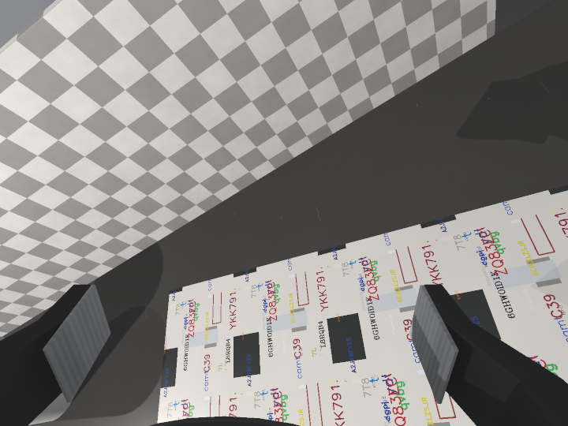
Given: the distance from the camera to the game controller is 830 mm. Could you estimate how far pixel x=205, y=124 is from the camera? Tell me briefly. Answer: Measured from the camera, pixel x=205, y=124 is 629 mm away.
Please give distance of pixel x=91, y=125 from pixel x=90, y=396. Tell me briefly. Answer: From pixel x=91, y=125 to pixel x=90, y=396 it is 427 mm.
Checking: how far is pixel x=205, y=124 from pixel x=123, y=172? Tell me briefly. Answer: Straight-line distance, pixel x=205, y=124 to pixel x=123, y=172: 182 mm.
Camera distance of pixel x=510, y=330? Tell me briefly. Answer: The z-distance from the camera to pixel x=510, y=330 is 186 mm.
